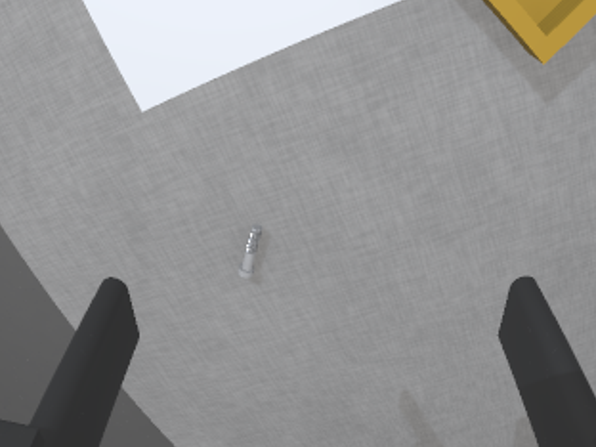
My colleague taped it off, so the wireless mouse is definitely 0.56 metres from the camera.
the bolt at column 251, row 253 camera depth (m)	0.246
